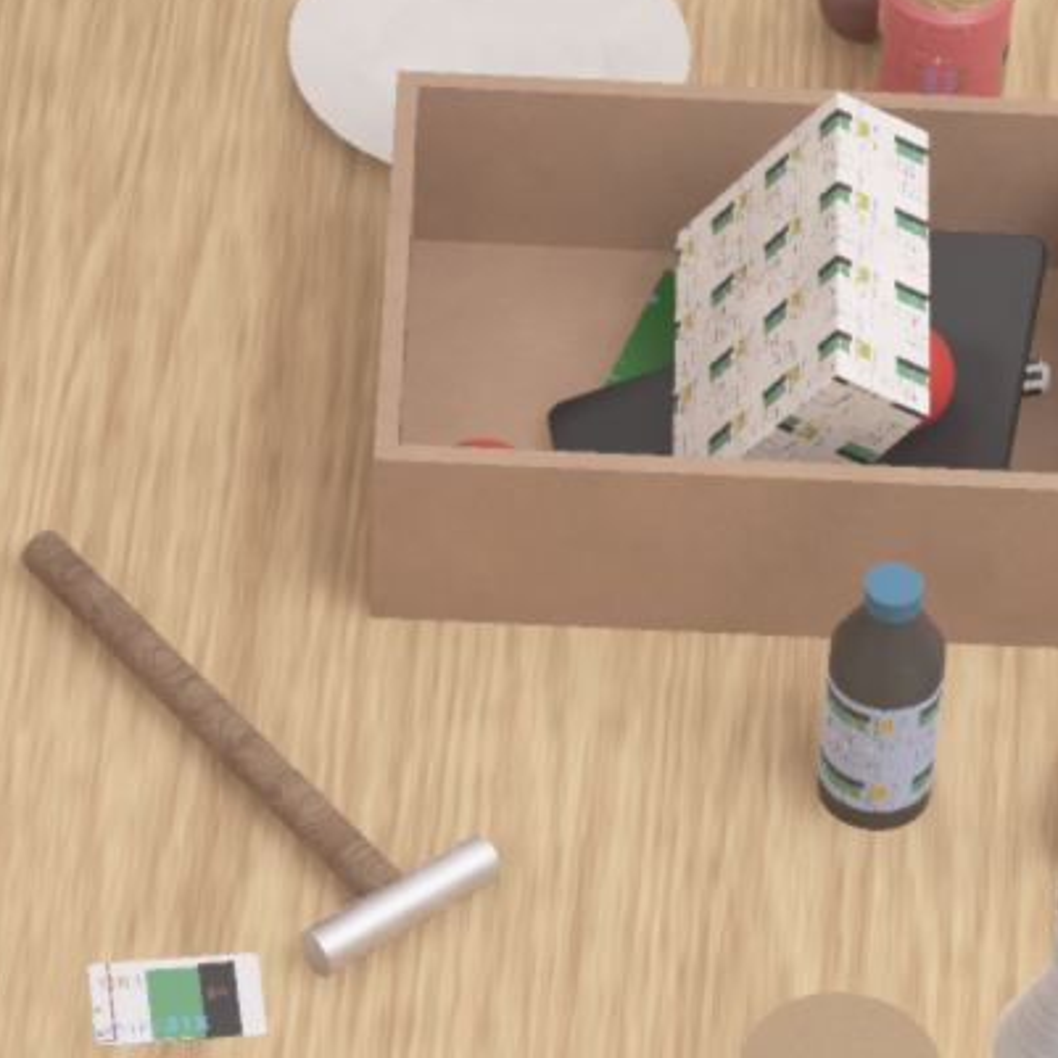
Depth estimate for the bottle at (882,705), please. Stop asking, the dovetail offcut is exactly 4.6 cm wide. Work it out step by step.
Actual size ≈ 5.8 cm
Endpoints: (828, 691), (940, 702)
Size in pixels = sqrt((940 - 828)^2 + (702 - 691)^2) = 113 px
Focal length ≈ 7870 px
Distance from the camera = focal length * actual size / size in pixels = 7870 * 5.8 / 113 = 403.9 cm
